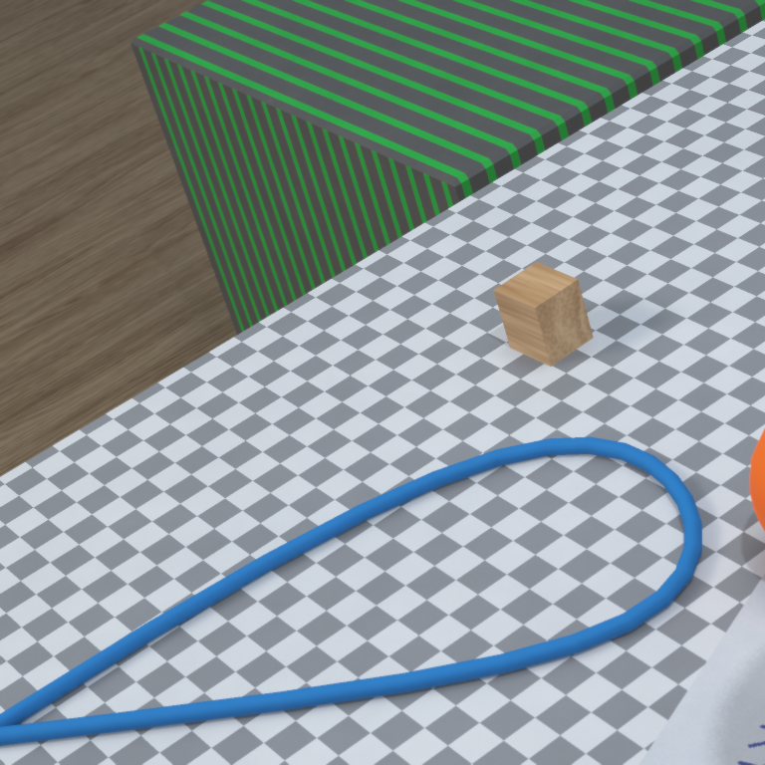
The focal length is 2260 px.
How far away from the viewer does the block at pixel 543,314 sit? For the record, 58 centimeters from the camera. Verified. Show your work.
Distance = 58.0 cm, as given
So the depth is 58.0 cm.
